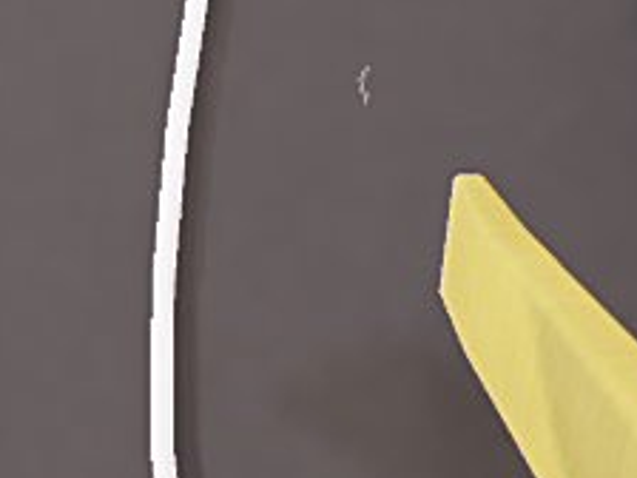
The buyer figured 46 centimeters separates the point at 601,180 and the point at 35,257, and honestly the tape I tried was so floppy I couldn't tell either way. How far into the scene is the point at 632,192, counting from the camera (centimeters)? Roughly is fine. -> about 22 centimeters
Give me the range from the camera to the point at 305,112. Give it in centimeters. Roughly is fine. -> about 22 centimeters
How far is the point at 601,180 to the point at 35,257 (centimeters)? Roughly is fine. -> about 11 centimeters
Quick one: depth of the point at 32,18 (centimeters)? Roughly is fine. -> about 22 centimeters
